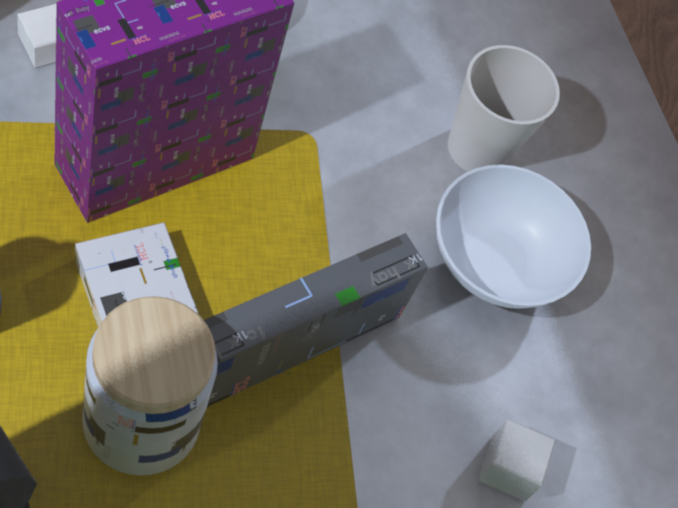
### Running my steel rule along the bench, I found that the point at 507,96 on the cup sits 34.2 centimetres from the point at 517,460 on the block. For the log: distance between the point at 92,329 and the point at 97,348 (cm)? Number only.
15.6

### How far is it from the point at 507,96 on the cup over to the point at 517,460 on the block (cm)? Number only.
34.2

